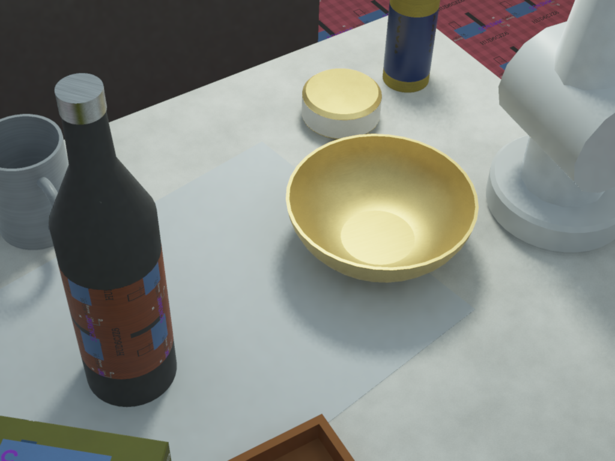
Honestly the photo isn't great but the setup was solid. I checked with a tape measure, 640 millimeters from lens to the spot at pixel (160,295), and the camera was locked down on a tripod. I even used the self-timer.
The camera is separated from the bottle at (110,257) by 583 millimeters.
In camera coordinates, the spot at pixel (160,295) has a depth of 640 millimeters.
